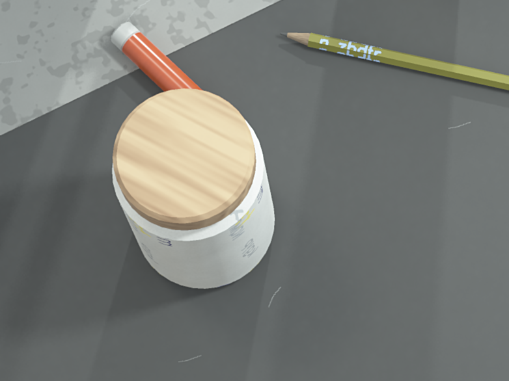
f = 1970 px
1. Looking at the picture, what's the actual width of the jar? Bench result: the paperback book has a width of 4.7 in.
Maybe 2.6 in.
